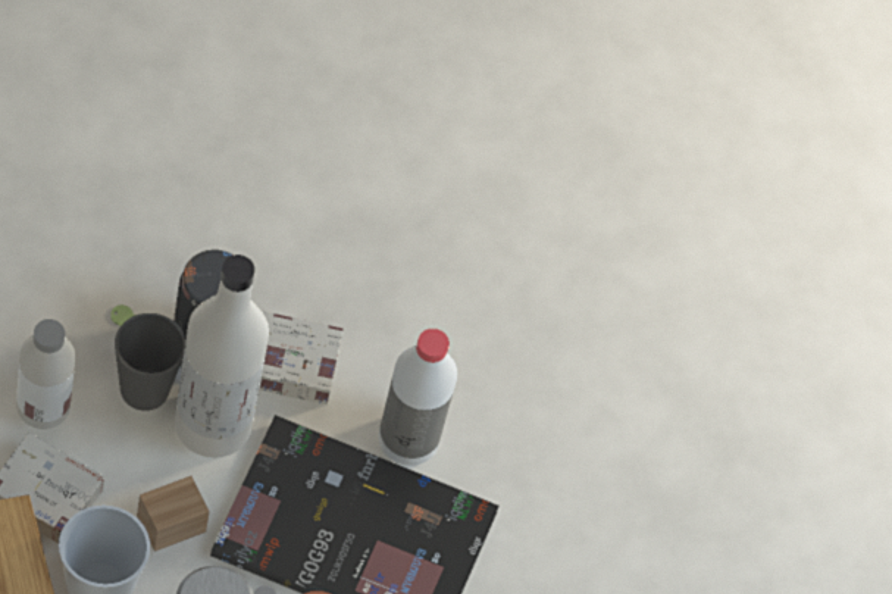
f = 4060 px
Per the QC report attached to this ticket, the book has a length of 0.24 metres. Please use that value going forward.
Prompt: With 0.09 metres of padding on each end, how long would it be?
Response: It works out to 0.42 metres.

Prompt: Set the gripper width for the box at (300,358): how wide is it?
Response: 0.07 metres

